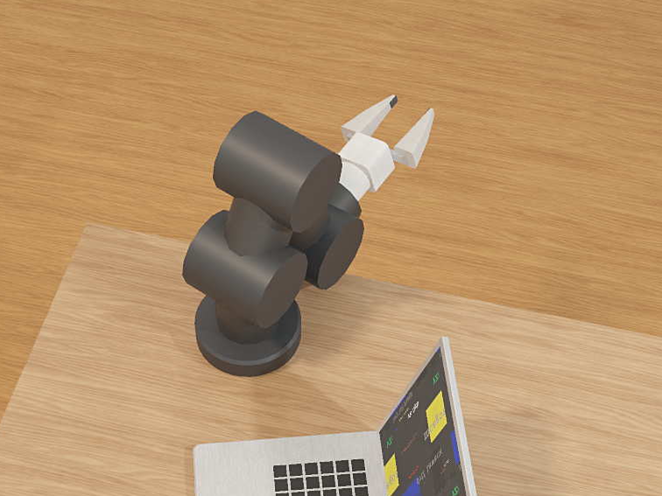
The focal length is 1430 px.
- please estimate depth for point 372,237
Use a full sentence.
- The camera depth at point 372,237 is 274 cm.
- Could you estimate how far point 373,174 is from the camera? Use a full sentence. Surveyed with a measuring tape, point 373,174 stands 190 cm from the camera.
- Measured from the camera, point 373,174 is 190 cm away.
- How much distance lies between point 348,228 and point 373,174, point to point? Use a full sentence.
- From point 348,228 to point 373,174 it is 11 cm.
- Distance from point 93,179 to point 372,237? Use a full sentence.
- The distance from point 372,237 to point 93,179 is 57 cm.
